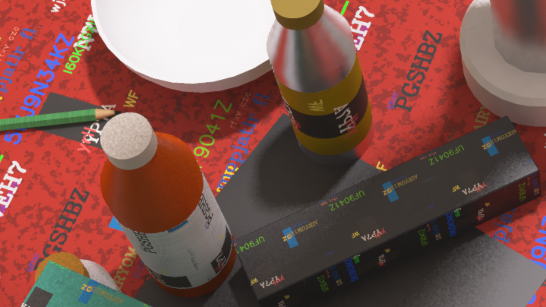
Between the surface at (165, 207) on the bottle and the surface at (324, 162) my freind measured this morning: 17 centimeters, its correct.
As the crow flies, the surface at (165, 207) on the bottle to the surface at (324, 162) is 17 centimeters.
